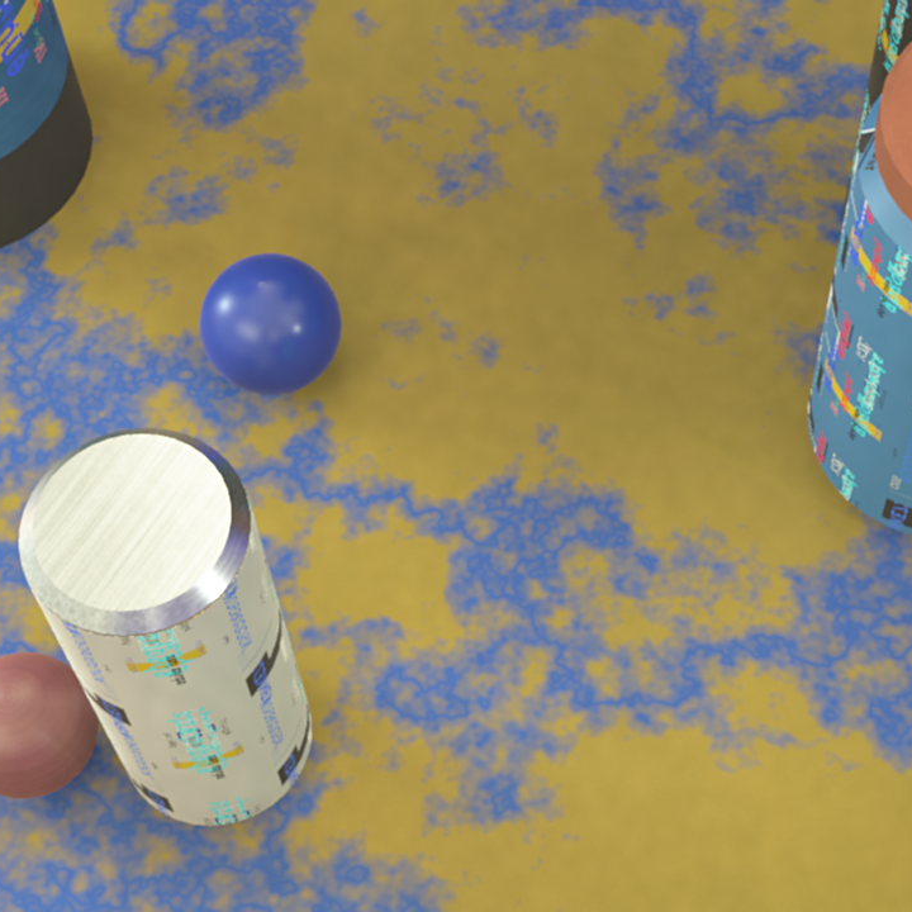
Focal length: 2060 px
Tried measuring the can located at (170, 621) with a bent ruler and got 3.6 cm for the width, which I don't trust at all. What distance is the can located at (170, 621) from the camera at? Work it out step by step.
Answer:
Actual span ≈ 5.1 cm
Endpoints: (77, 675), (271, 579)
Apparent span = √((271 − 77)² + (675 − 579)²) = 216 px
Depth = focal length × actual span / apparent span = 2060 × 5.1 / 216 = 48.6 cm
